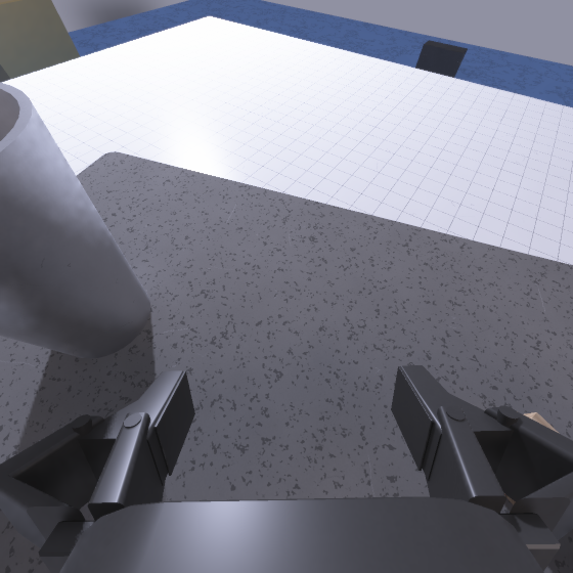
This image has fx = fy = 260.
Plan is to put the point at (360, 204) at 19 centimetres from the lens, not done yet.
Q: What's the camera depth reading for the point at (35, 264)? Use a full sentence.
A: The depth of the point at (35, 264) is 7.8 centimetres.
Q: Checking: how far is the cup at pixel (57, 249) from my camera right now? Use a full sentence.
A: The camera depth at the cup at pixel (57, 249) is 8.2 centimetres.
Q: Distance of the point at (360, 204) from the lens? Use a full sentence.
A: The camera depth at the point at (360, 204) is 20.6 centimetres.
